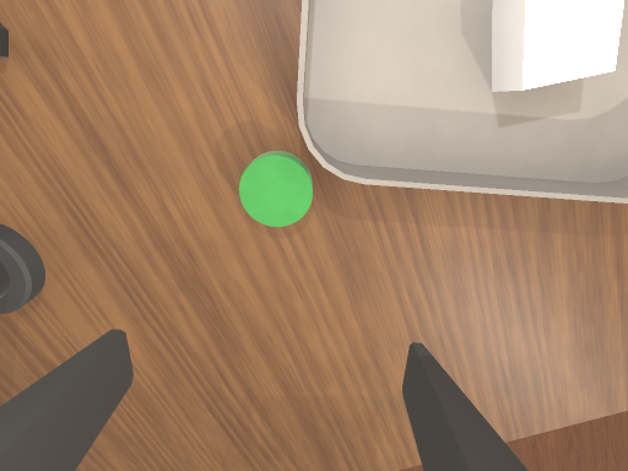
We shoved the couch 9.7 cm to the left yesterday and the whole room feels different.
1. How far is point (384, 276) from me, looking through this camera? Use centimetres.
It's roughly 32.3 cm from the lens.
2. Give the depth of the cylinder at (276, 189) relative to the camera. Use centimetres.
It's roughly 26.4 cm from the lens.
